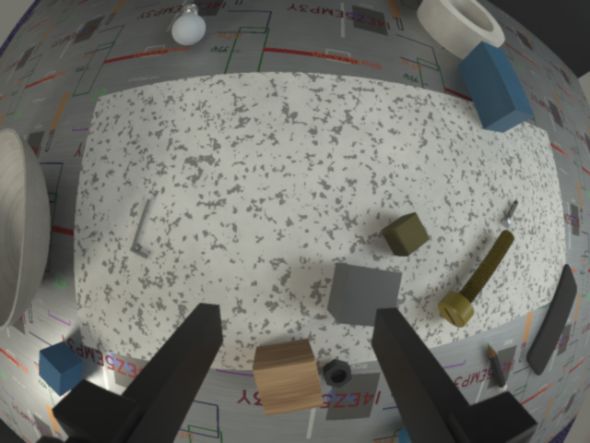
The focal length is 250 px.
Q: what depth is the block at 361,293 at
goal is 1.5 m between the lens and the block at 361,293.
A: 0.139 m
